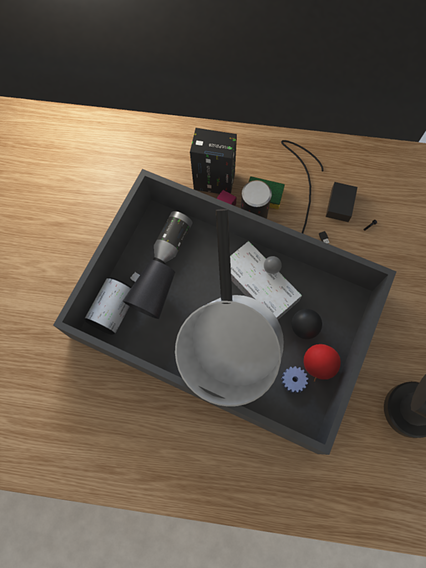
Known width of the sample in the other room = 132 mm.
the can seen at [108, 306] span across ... 72 mm.
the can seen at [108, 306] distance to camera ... 1075 mm.
